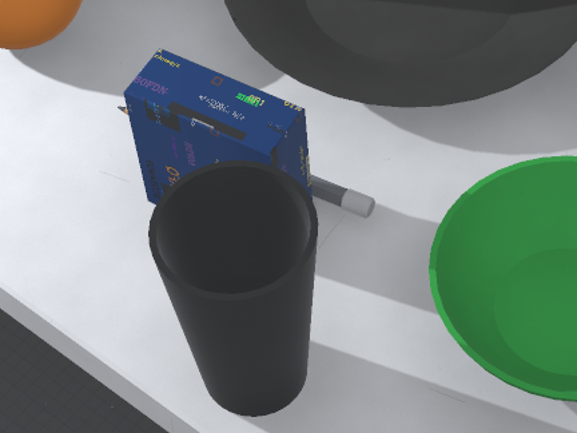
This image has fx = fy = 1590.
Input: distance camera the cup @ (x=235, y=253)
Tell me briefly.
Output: The distance from the camera to the cup @ (x=235, y=253) is 67.2 cm.
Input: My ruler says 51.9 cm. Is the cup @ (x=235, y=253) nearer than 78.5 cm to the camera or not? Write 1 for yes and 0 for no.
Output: 1
